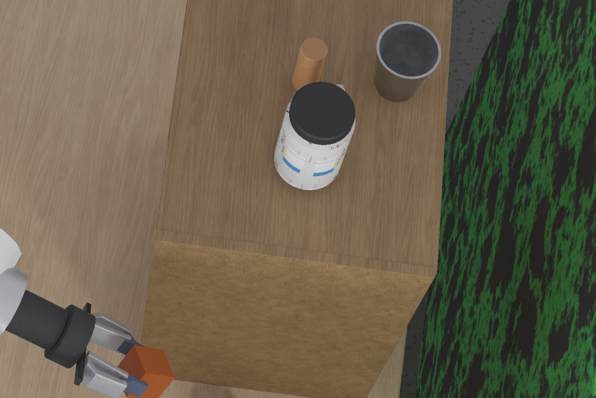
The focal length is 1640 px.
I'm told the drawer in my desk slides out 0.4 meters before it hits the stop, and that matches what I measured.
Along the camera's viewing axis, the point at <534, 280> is 2.2 meters out.
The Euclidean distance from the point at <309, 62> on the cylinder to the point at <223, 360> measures 0.5 meters.
